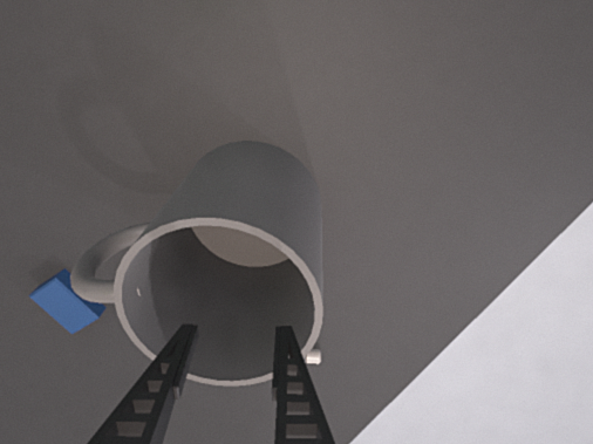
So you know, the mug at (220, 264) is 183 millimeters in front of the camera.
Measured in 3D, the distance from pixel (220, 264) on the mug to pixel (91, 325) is 82 millimeters.
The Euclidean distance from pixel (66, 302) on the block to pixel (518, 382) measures 1008 millimeters.
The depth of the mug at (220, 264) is 183 millimeters.
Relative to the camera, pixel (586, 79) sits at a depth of 149 millimeters.
